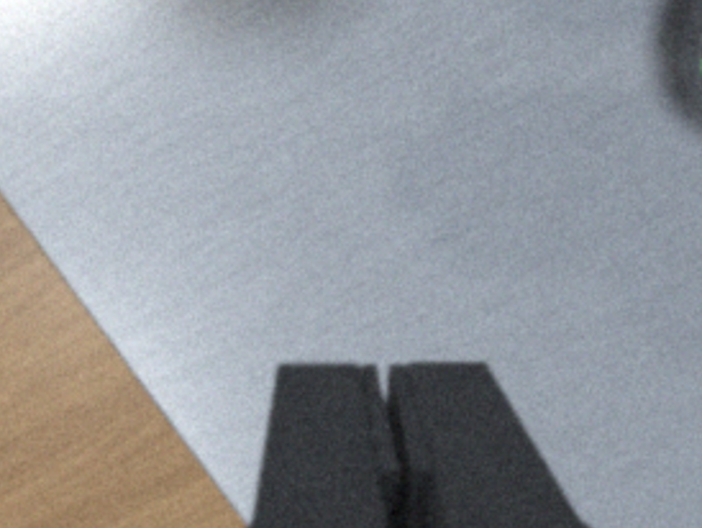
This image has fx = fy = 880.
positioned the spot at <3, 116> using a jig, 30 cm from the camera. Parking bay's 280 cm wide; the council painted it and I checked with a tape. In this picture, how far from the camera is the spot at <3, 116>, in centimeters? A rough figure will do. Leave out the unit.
30
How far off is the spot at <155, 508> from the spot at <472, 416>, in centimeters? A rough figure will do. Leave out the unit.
157
